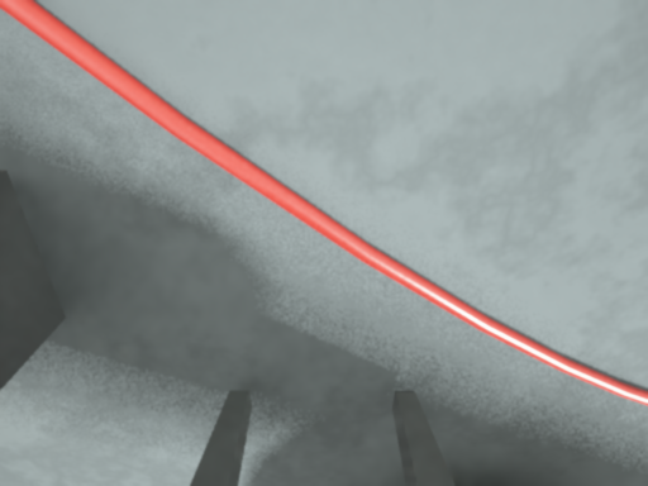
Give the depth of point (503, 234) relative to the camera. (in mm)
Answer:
89 millimeters.
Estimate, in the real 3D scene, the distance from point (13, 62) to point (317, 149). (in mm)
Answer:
62 millimeters.
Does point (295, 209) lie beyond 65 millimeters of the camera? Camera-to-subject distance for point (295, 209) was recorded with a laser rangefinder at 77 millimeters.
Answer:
Yes.
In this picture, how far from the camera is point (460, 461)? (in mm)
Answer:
141 millimeters.
